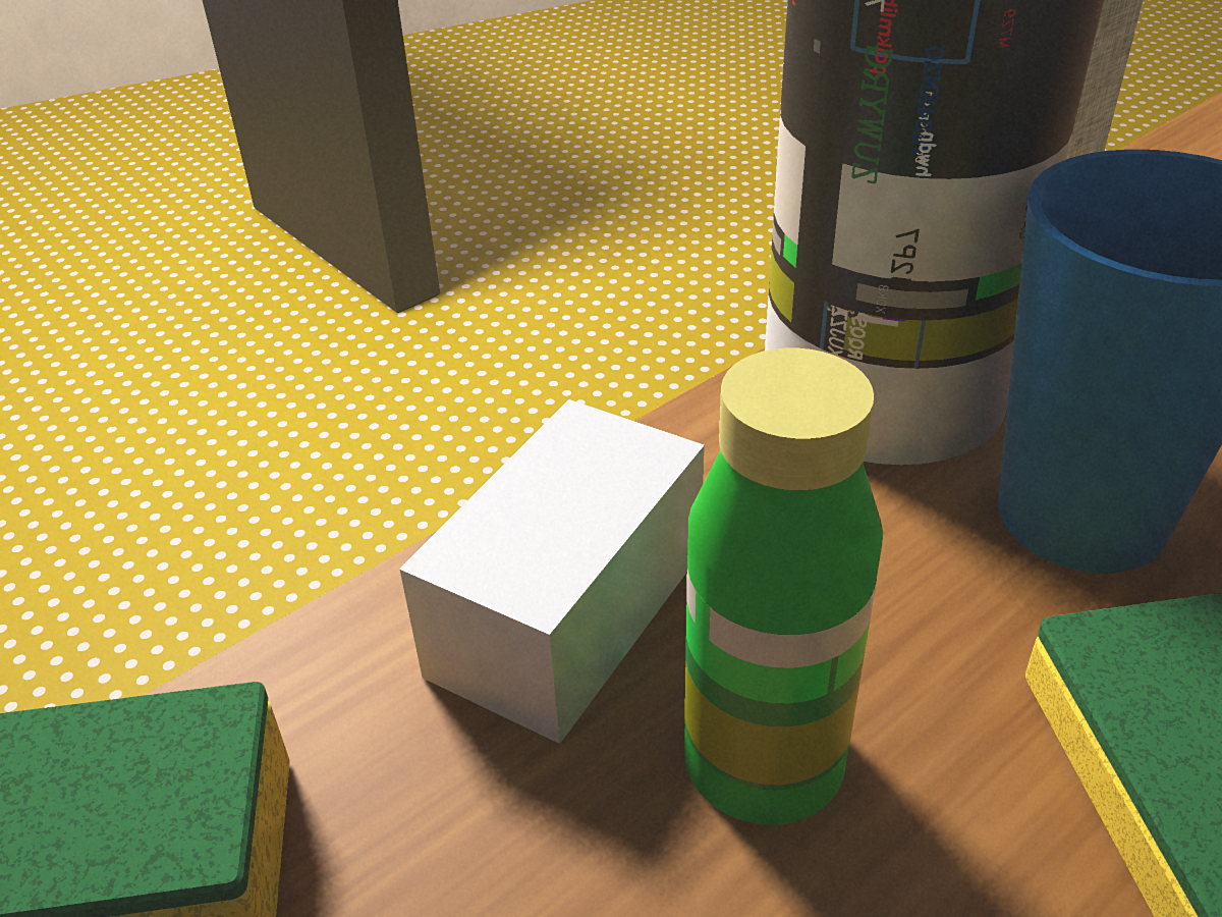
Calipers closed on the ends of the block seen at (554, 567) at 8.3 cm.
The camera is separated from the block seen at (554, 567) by 26.6 cm.
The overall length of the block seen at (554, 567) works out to 8.3 cm.
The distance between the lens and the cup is 26.4 cm.
